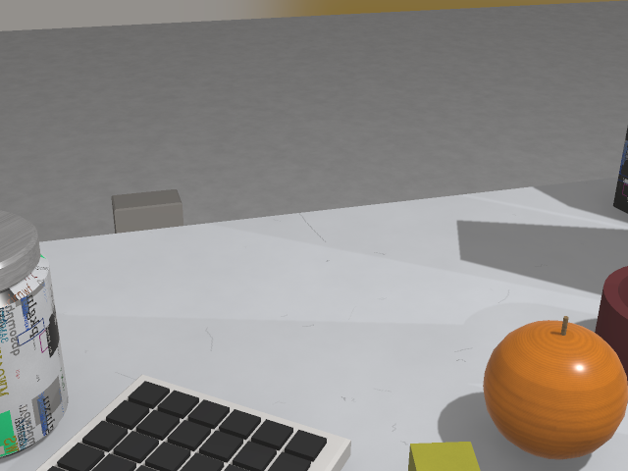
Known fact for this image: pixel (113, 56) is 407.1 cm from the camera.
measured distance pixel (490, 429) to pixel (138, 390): 19.3 cm.
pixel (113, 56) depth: 407.1 cm.
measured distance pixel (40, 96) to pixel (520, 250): 317.4 cm.
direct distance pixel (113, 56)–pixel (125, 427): 383.3 cm.
